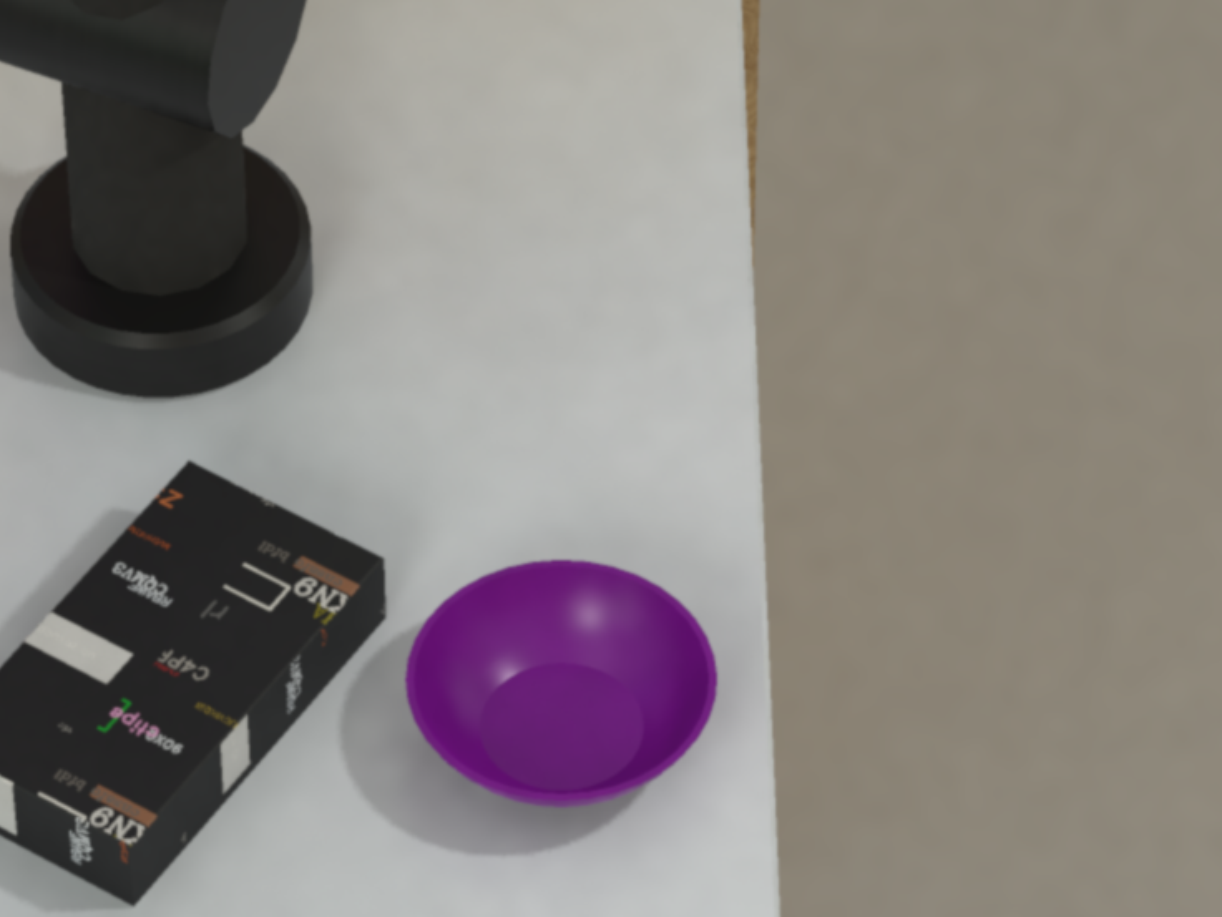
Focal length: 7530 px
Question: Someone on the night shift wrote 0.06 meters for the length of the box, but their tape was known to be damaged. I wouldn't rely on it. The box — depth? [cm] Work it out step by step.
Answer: Actual span ~ 16.3 cm
Edges: (16, 843), (301, 517)
Span in the image = sqrt((301 - 16)**2 + (843 - 517)**2) = 433 px
Depth = focal length * actual span / span in the image = 7530 * 16.3 / 433 = 283.5 cm
